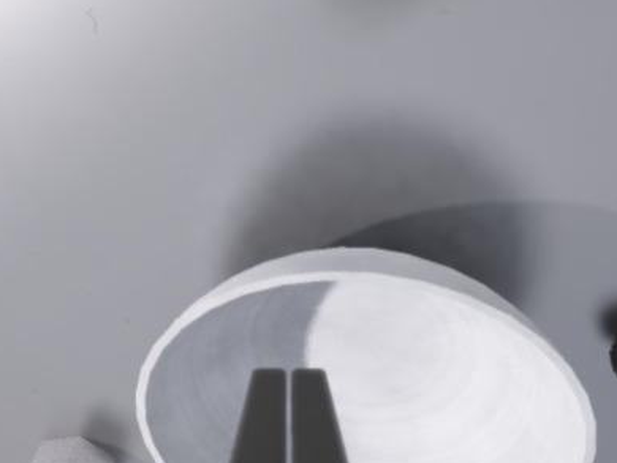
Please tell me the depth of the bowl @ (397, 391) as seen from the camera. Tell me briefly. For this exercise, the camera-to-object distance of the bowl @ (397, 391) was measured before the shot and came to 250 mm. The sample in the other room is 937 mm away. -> You said it's 250 mm.
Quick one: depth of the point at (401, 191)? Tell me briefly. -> Depth: 203 mm.
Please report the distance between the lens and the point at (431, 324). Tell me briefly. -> That's 228 mm.
